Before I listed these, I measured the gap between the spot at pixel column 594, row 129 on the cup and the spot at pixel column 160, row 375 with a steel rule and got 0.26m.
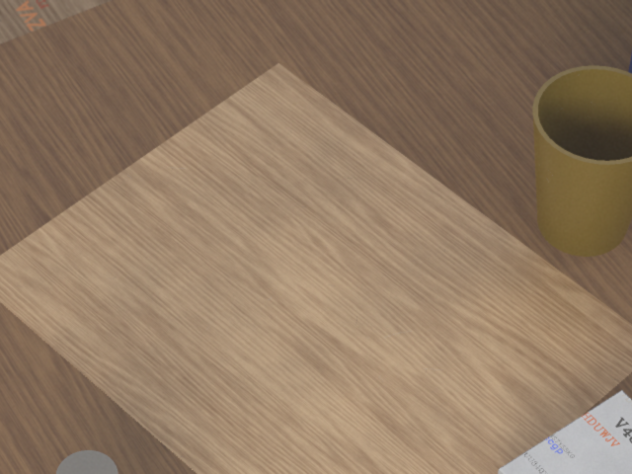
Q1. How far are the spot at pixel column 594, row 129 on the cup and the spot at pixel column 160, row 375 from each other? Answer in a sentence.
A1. It comes to 0.26m.

